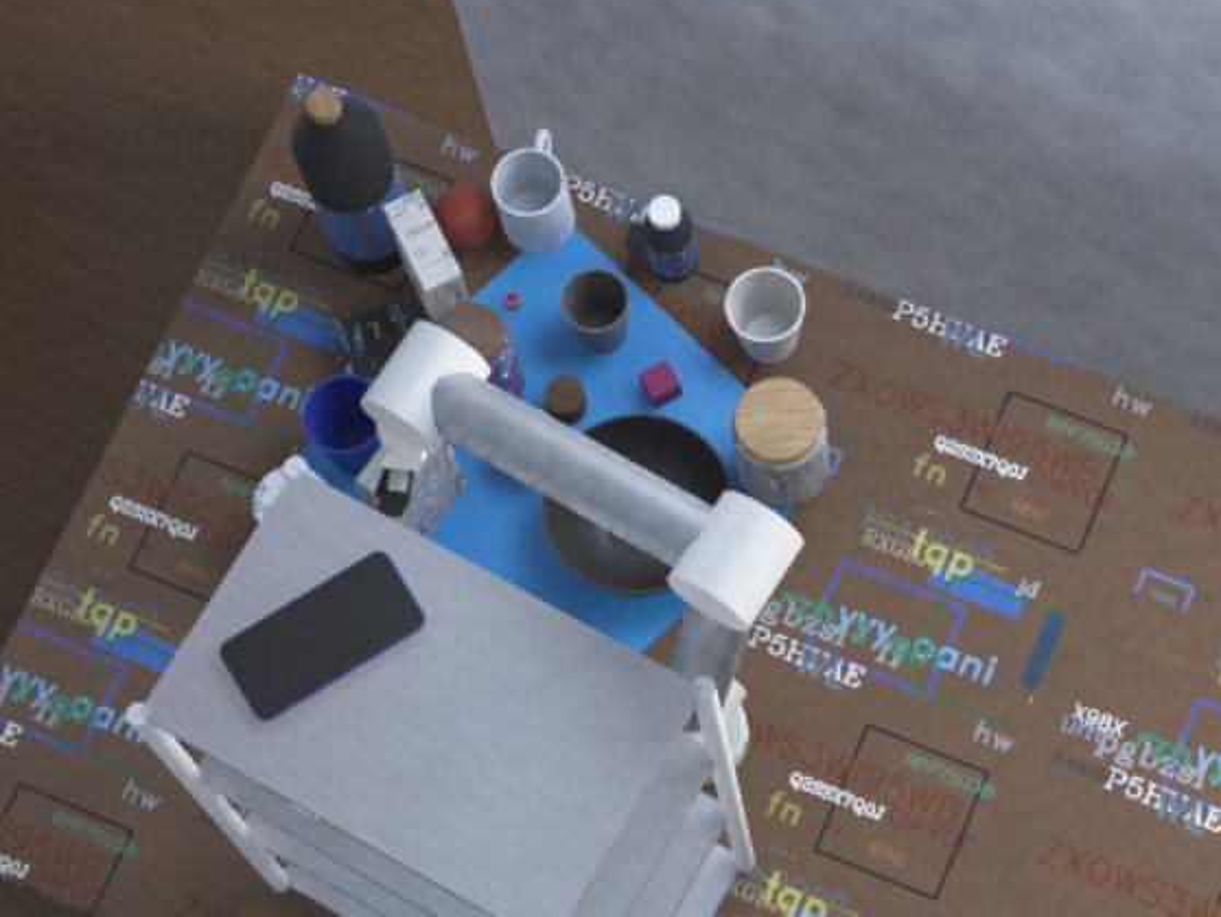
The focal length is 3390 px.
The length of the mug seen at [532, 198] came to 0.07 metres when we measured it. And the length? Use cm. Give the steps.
Actual size ≈ 7.0 cm (as stated)
No estimate is needed, so the answer is 7.0 cm.
